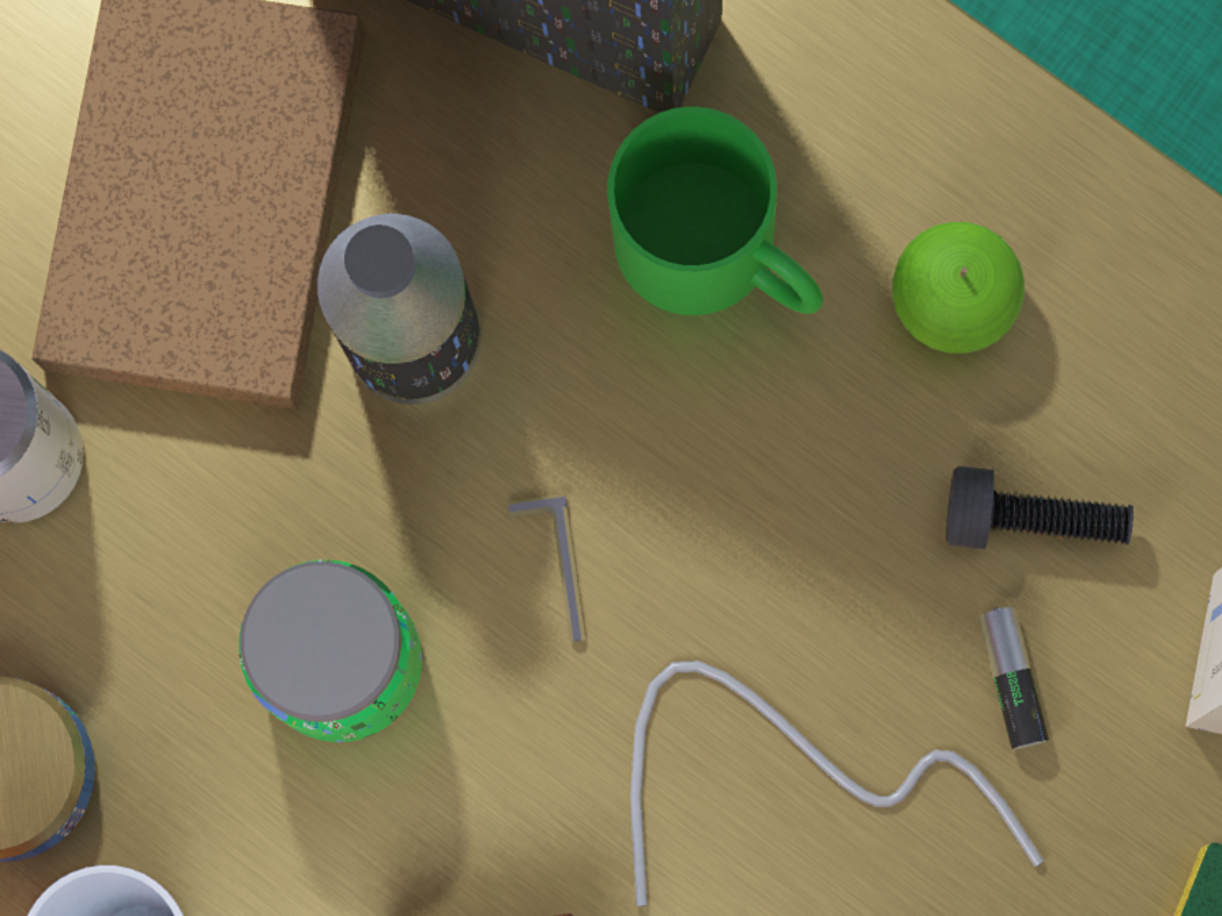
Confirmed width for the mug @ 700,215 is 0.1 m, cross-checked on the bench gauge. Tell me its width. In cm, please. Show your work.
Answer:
True span ~ 10.0 cm (from the question)
Answer: 10.0 cm
